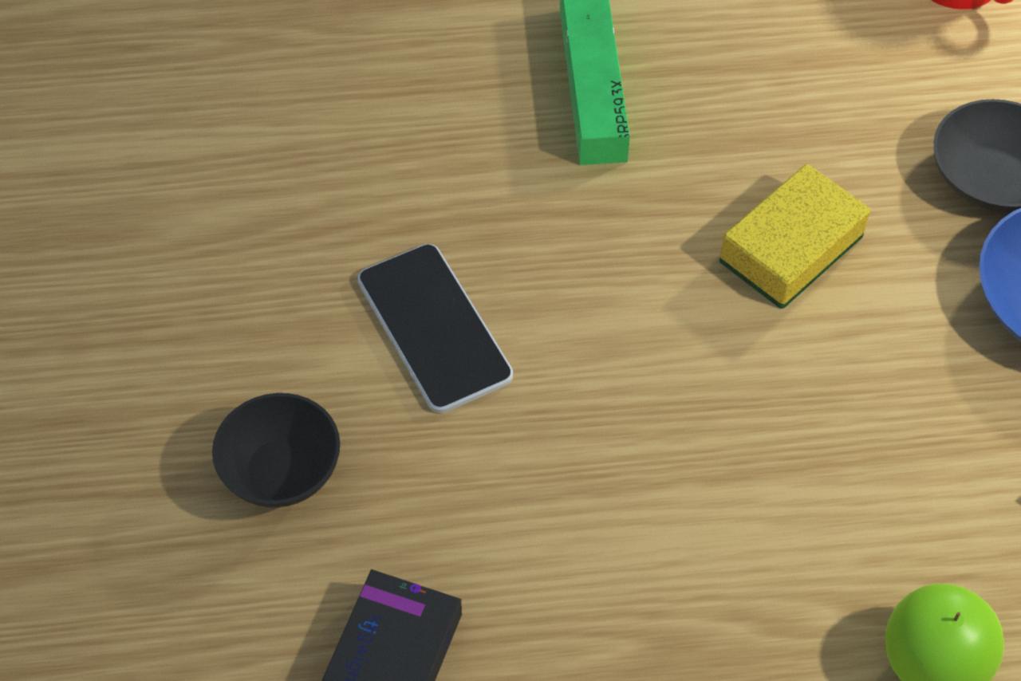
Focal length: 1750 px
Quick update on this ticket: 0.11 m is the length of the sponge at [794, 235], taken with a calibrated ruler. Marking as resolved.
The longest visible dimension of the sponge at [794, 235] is 0.11 m.
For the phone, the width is 0.07 m.
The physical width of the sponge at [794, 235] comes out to 0.07 m.
